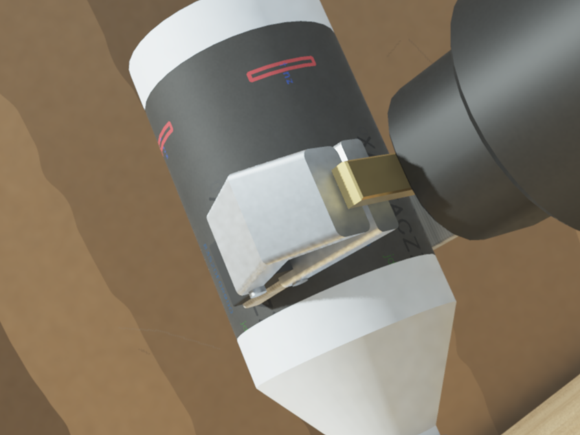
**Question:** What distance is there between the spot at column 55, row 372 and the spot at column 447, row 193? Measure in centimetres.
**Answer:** 24 centimeters

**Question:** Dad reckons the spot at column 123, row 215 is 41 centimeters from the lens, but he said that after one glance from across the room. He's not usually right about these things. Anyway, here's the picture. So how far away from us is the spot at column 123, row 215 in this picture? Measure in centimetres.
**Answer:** 40.4 centimeters

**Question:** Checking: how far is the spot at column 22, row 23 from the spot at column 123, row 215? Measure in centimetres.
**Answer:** 9 centimeters

